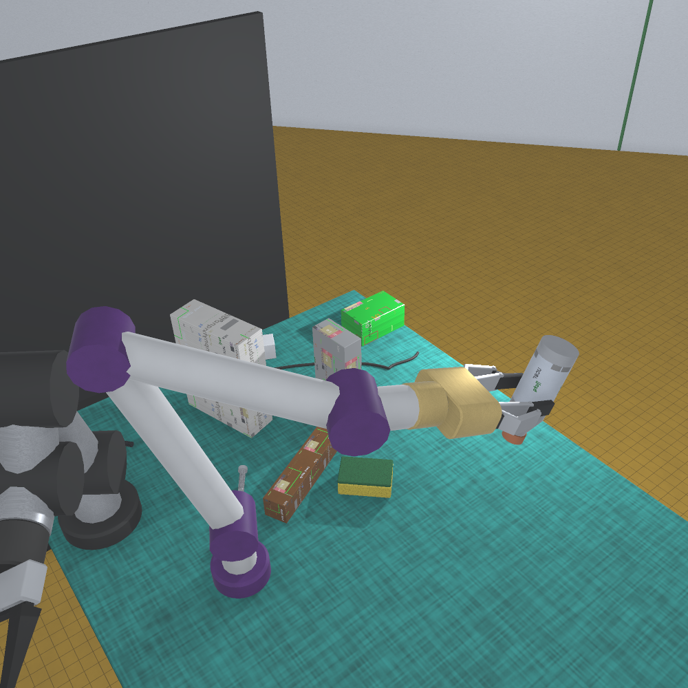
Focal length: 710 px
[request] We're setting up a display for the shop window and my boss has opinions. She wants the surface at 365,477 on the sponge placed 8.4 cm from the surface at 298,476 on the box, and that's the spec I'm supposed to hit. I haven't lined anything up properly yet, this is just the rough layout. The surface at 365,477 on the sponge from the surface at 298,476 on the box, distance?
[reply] 10.7 cm.
